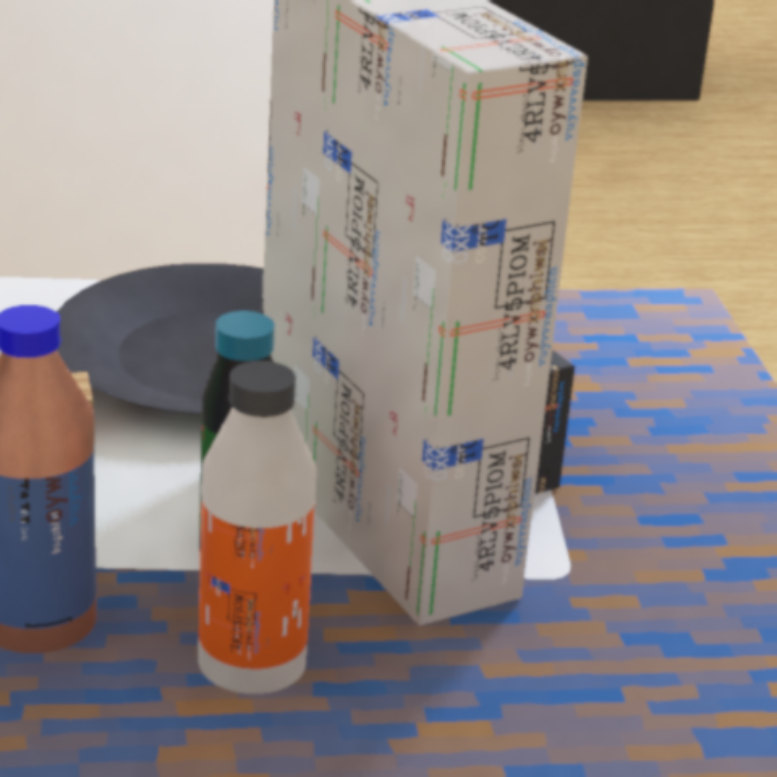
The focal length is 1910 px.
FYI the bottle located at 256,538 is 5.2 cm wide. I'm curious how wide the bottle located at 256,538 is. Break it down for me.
Actual size ~ 5.2 cm (as stated)
Answer: 5.2 cm
